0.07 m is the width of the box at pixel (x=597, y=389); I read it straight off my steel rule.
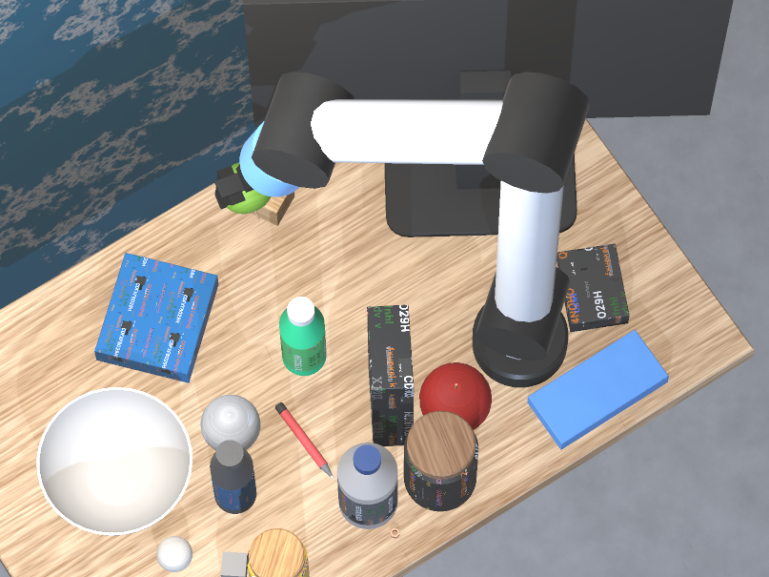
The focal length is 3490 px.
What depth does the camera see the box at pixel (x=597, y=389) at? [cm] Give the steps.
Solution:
Actual size ~ 7.0 cm, as given
Edge pixels: (581, 363), (614, 415)
Size in the image = sqrt((614 - 581)**2 + (415 - 363)**2) = 62 px
Distance from the camera = focal length * actual size / size in the image = 3490 * 7.0 / 62 = 394.0 cm
